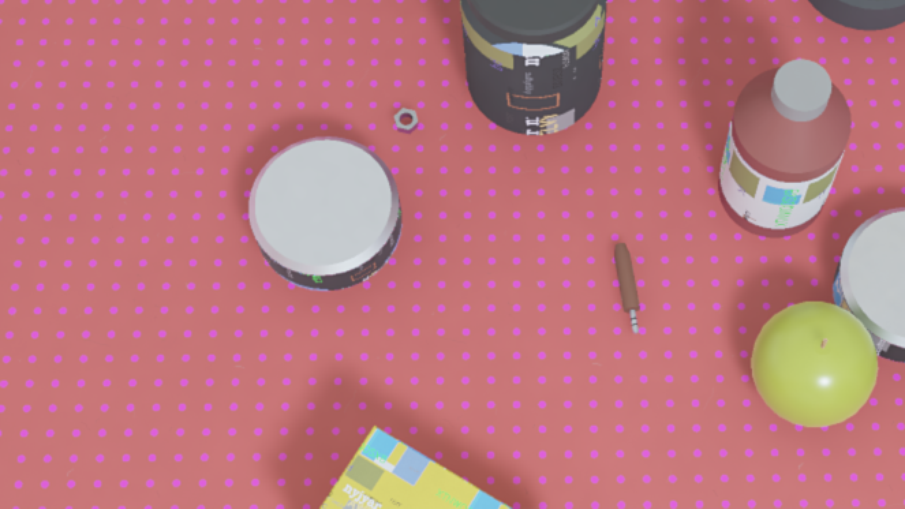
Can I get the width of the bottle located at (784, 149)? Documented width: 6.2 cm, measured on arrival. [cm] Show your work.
Physical size = 6.2 cm (from the question)
No estimate is needed, so the answer is 6.2 cm.
